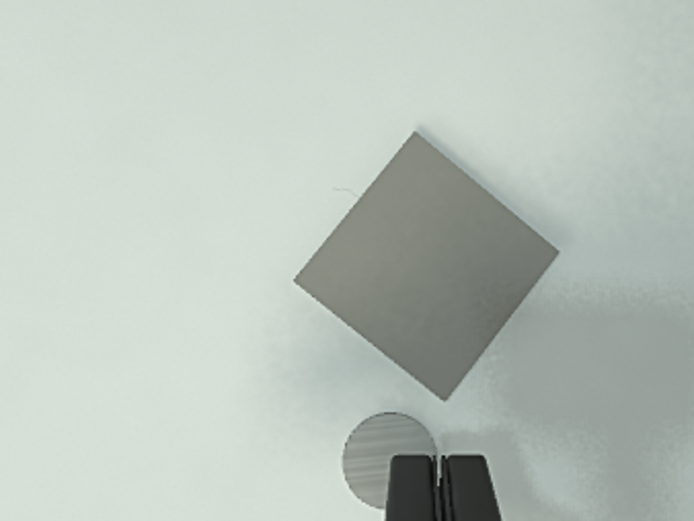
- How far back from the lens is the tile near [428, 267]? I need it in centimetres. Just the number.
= 20
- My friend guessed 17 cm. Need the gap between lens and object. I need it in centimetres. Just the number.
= 20
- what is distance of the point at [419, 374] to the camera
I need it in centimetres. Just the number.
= 19.8
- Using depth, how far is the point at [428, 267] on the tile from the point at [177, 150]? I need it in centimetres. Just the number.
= 6.5
